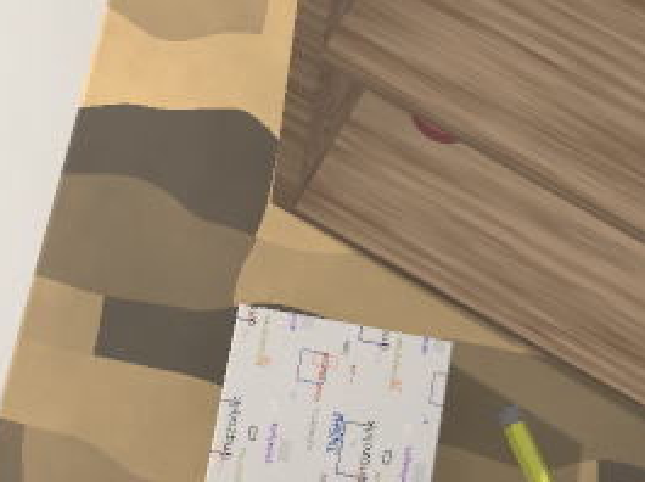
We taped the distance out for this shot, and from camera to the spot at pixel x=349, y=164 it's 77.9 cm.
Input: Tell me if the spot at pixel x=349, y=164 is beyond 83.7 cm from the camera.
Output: no
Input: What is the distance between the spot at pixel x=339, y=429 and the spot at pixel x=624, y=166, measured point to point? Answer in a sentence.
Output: It comes to 18.2 cm.
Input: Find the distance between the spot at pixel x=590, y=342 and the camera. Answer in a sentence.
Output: The depth is 76.7 cm.
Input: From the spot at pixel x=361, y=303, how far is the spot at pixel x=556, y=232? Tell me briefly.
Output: Straight line: 8.1 cm.
